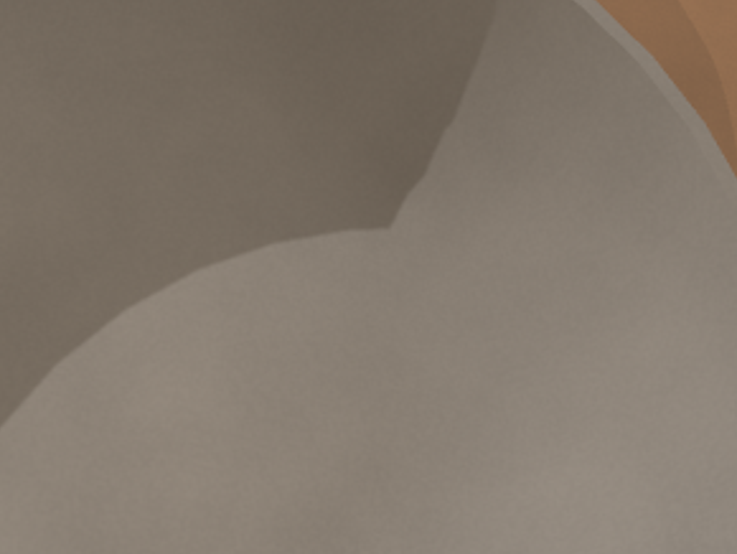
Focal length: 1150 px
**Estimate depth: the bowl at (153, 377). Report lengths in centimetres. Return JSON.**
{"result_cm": 16.1}

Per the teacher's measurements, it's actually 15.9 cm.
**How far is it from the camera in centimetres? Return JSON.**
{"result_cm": 15.9}

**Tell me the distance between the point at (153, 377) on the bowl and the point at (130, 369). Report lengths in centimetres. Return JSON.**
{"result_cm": 0.3}

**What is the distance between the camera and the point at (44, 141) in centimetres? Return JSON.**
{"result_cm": 17.2}

